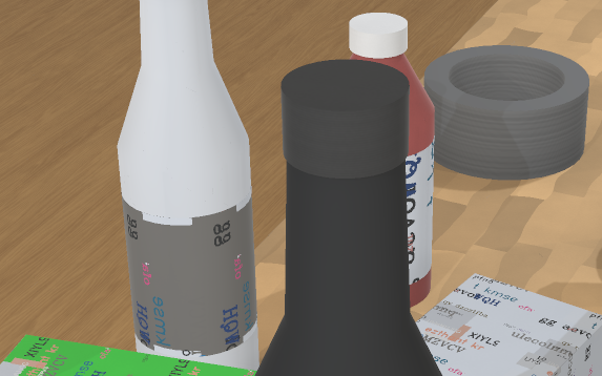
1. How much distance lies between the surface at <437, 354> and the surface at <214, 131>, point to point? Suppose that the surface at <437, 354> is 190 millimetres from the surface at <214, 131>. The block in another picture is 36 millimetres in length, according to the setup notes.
190 millimetres
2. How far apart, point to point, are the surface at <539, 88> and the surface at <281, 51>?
2441 millimetres
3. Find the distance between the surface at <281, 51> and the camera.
3570 millimetres
